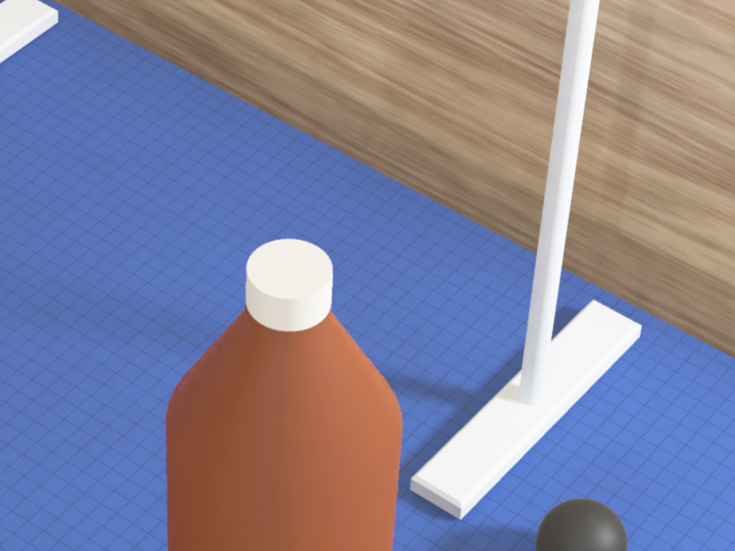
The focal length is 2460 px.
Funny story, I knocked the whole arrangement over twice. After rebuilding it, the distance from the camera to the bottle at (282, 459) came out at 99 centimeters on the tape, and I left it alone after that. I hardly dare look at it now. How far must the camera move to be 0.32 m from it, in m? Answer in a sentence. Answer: That would be 0.67 m.
